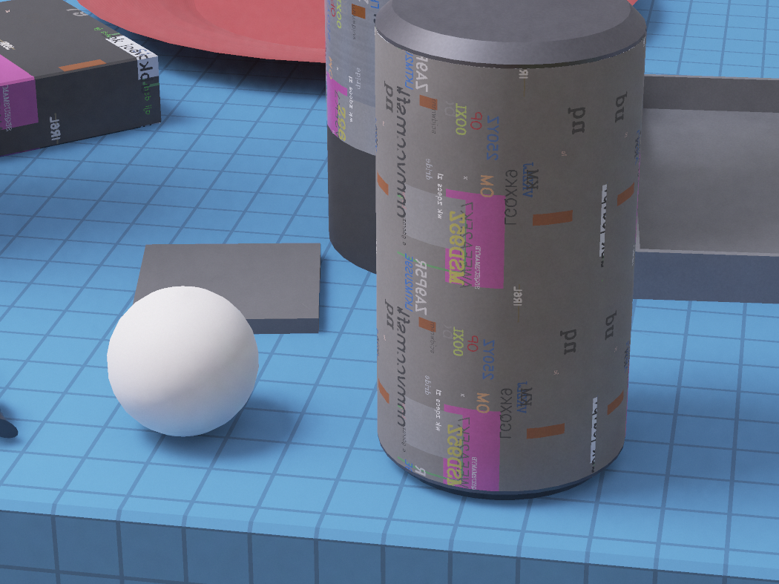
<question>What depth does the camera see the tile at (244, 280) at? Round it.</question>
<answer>63 cm</answer>
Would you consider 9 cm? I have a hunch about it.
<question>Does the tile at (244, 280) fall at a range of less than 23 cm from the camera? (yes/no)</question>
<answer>No</answer>
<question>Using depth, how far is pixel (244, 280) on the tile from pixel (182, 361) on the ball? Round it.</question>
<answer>10 cm</answer>
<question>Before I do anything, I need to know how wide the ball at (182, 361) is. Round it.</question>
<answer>4 cm</answer>
